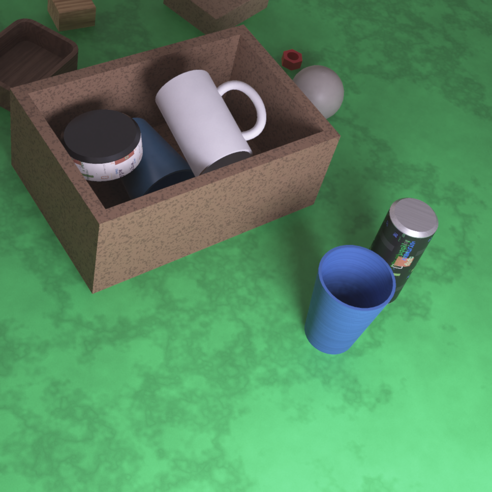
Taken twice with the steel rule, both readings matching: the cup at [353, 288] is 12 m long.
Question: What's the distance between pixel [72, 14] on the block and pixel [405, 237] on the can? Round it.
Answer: Close to 55 centimeters.

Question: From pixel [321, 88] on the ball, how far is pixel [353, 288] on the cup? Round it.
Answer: ~29 centimeters

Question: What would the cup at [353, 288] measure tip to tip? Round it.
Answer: Roughly 12 centimeters. The 12 m figure must have the wrong number or unit.

